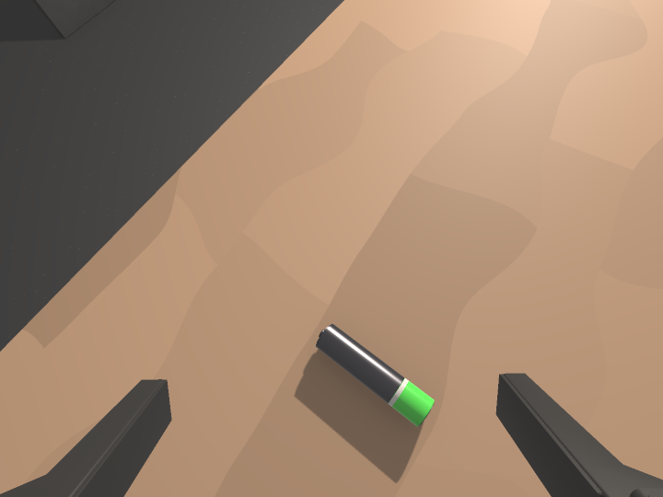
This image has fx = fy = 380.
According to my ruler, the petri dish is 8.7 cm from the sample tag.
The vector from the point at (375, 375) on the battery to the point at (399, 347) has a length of 1.8 cm.
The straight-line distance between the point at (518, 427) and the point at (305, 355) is 8 cm.
